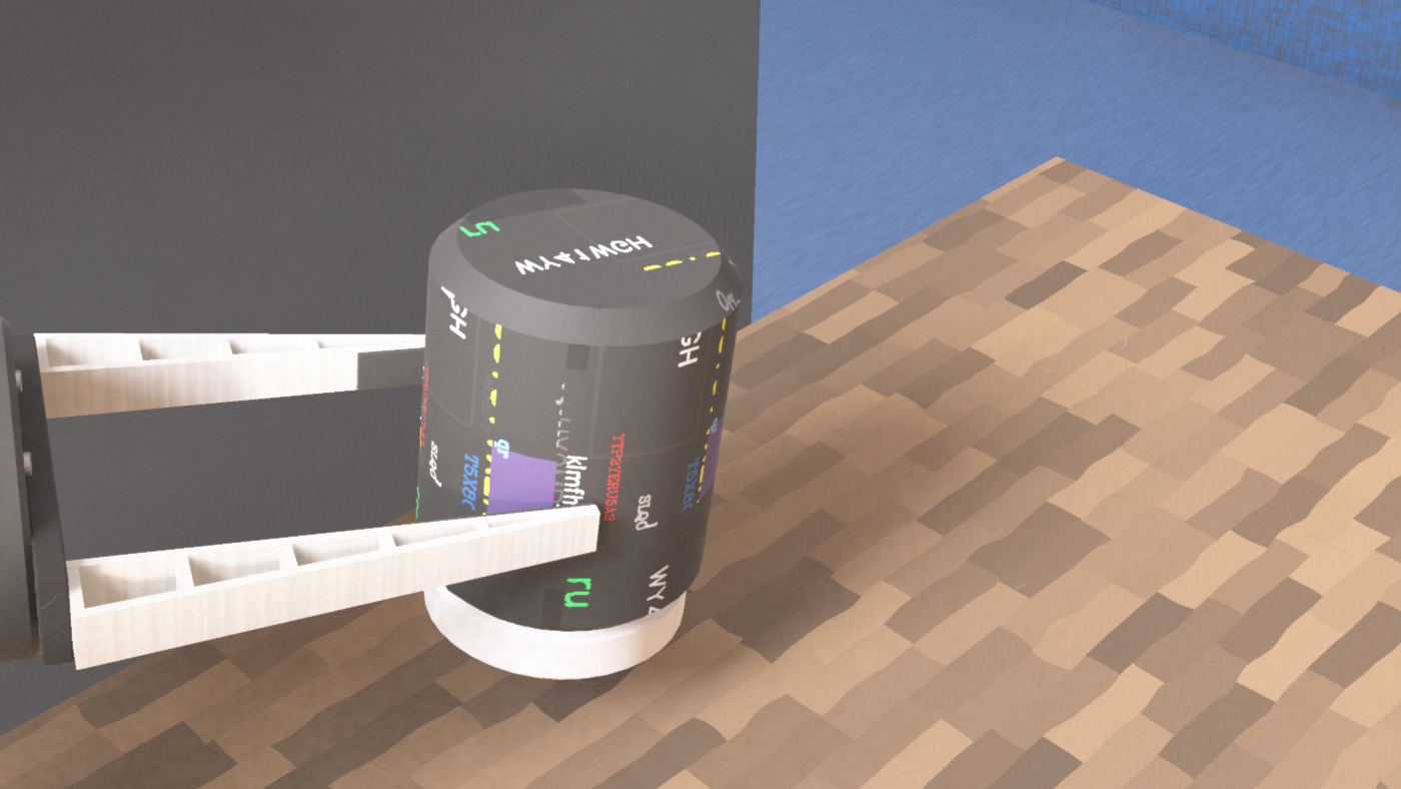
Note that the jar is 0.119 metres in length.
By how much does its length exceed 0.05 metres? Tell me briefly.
Going by the figure you gave, it's 0.069 metres.

